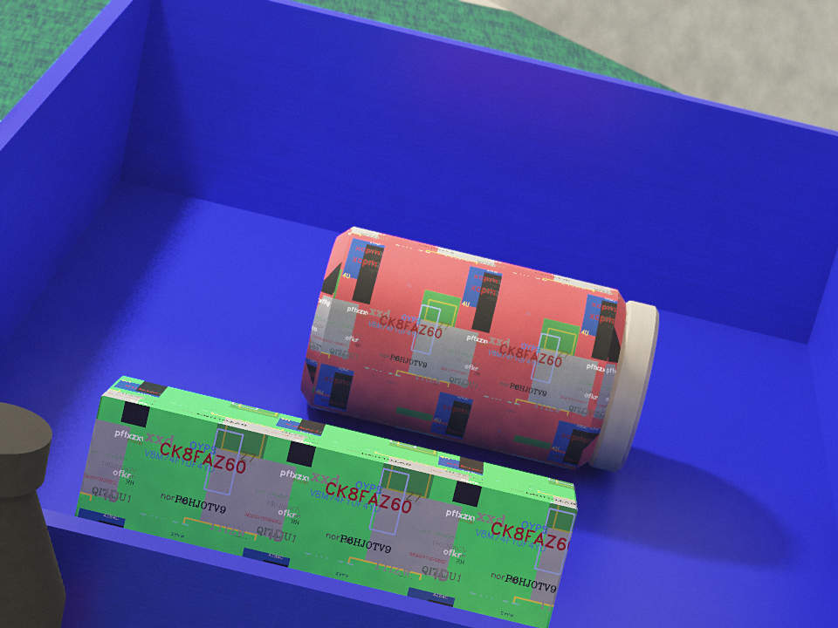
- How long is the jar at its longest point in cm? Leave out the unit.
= 14.6
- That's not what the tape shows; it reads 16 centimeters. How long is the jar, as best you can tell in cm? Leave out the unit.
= 16
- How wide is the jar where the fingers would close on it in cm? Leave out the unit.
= 8.9
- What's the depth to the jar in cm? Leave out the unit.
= 108.1
